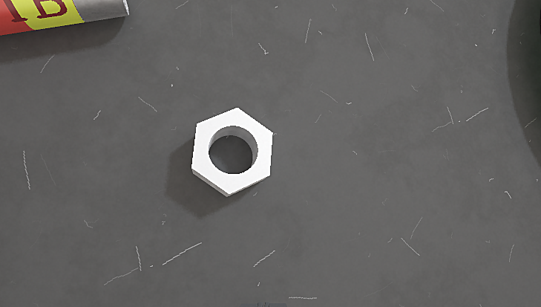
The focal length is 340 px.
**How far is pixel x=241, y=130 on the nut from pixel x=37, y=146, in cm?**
8.5

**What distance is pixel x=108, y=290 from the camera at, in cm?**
14

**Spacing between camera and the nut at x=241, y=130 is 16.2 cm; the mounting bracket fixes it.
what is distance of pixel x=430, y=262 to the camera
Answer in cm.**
18.1

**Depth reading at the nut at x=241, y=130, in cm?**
16.2

